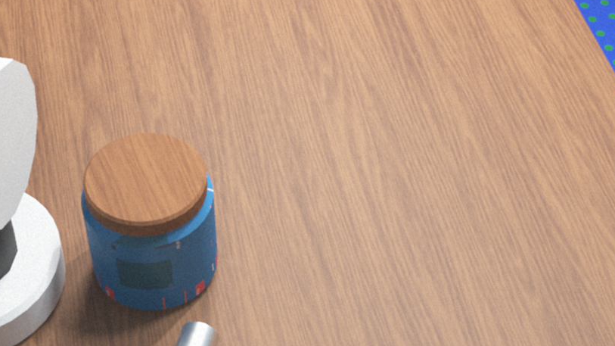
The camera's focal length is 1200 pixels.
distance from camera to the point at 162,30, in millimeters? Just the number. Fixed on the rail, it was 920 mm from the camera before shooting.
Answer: 920
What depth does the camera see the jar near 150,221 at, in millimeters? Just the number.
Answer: 683
